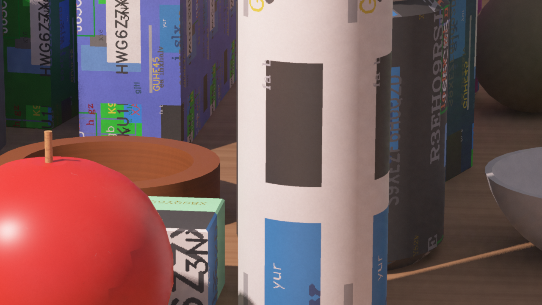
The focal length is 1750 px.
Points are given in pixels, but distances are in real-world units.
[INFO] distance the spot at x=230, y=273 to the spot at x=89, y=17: 218mm
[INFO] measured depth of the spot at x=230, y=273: 694mm
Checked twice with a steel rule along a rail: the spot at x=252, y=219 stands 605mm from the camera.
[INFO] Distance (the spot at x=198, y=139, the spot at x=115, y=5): 94mm
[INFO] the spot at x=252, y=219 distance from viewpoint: 605mm
